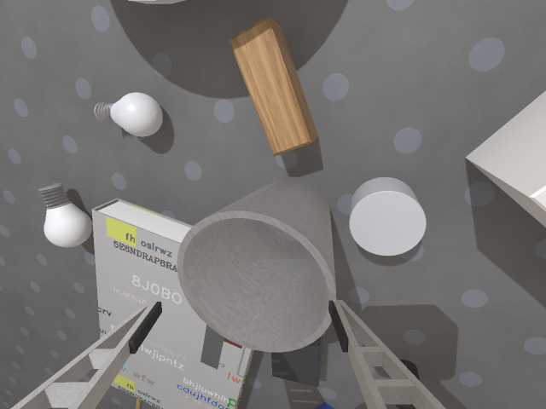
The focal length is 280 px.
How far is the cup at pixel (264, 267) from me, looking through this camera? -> 6.7 inches
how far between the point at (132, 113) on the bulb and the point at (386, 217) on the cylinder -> 6.3 inches
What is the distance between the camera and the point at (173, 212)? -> 8.7 inches
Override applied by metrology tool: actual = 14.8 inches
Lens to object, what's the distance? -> 14.8 inches
